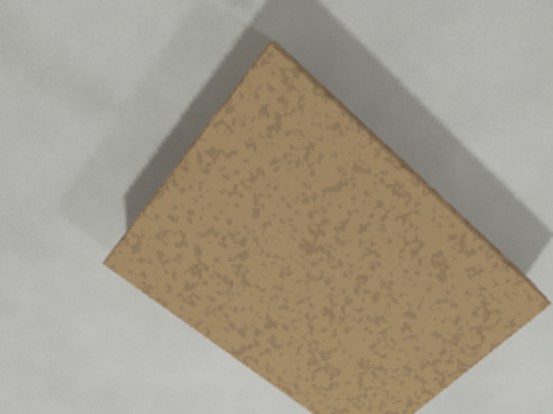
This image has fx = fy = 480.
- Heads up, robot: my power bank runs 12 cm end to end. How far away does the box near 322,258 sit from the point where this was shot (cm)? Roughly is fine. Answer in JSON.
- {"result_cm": 17}
